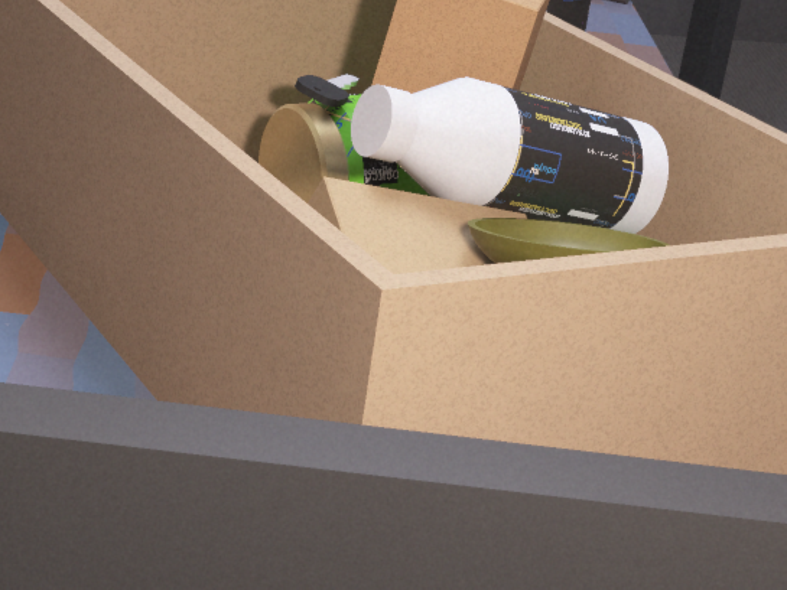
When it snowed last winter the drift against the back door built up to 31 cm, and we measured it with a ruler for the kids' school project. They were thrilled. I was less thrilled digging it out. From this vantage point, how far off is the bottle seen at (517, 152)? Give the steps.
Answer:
Actual size ≈ 5.1 cm
Edges: (496, 208), (523, 91)
Apparent size = √((523 - 496)² + (208 - 91)²) = 120 px
Focal length ≈ 1740 px
Distance from the camera = focal length · actual size / apparent size = 1740 · 5.1 / 120 = 74.0 cm
